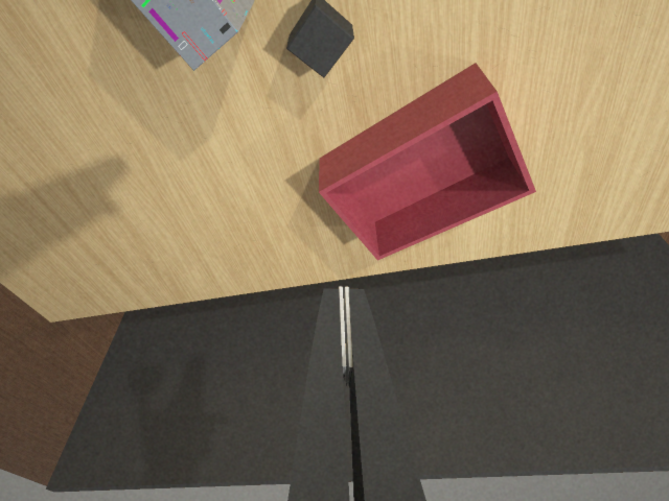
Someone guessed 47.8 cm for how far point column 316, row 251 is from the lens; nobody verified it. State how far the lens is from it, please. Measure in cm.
About 55.3 cm from the camera.

